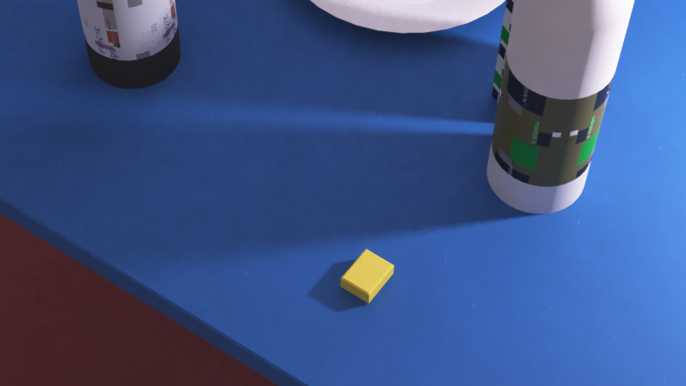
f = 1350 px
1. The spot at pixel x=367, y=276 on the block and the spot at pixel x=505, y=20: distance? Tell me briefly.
About 10.2 inches, straight-line.
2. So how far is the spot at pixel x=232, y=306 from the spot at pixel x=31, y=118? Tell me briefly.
11.1 inches
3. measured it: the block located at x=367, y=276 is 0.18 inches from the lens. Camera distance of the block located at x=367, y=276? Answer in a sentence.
About 44.8 inches, going by the photo. Is 0.18 inches a typo?
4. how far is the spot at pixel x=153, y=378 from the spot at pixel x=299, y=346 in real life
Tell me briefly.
Approximately 40.4 inches.
